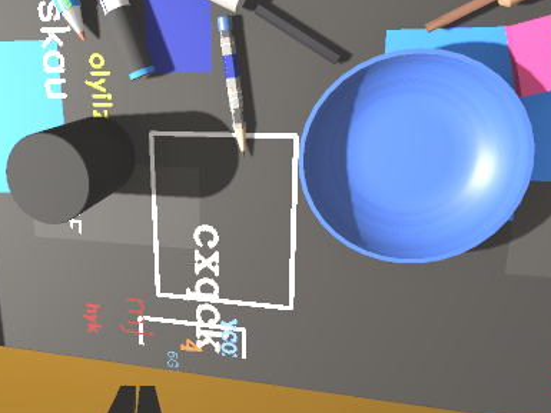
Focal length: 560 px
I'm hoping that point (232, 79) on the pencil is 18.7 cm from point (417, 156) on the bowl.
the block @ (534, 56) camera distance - 34.8 cm
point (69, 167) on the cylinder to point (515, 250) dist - 29.5 cm
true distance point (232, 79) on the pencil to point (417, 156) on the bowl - 13.1 cm
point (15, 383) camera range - 166.3 cm
